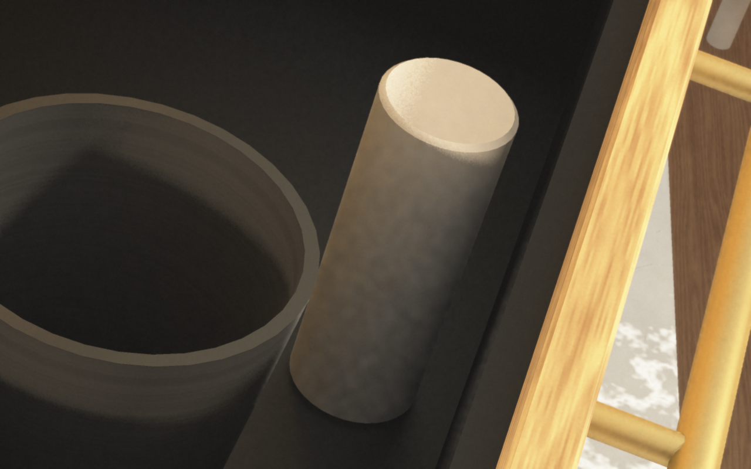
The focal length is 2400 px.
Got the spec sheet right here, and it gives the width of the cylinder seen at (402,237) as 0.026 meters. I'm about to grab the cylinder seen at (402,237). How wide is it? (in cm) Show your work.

True size = 2.6 cm (from the question)
Answer: 2.6 cm
